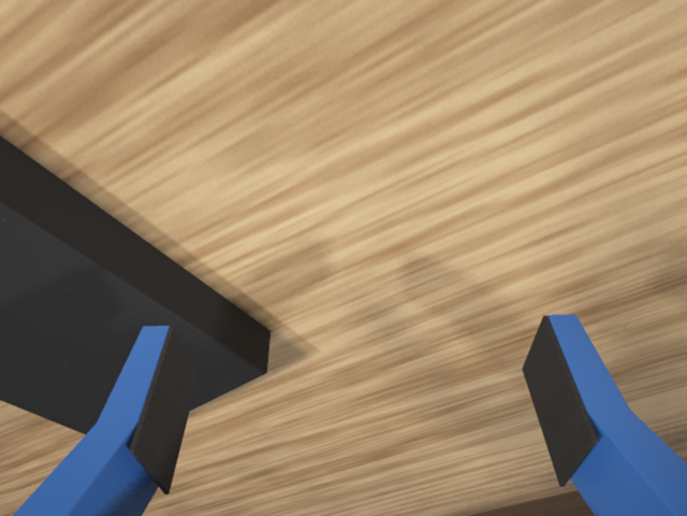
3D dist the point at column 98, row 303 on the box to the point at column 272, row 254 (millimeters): 65
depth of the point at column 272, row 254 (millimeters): 188
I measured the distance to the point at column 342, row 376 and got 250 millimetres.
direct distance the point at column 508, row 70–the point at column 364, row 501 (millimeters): 337
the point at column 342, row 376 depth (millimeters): 250
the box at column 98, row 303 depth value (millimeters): 168
